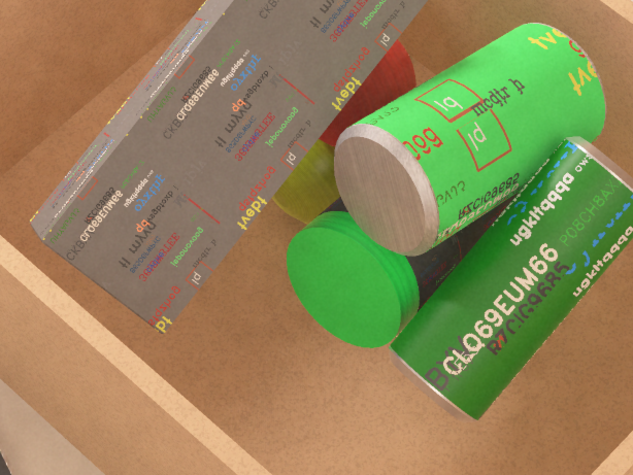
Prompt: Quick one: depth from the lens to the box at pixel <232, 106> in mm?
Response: 992 millimetres

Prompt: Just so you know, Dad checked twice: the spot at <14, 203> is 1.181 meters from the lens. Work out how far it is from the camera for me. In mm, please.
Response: 1181 millimetres

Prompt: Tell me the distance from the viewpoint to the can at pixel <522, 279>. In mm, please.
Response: 976 millimetres

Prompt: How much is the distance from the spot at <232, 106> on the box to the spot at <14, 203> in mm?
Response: 230 millimetres

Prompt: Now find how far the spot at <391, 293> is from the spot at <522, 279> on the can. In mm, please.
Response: 66 millimetres

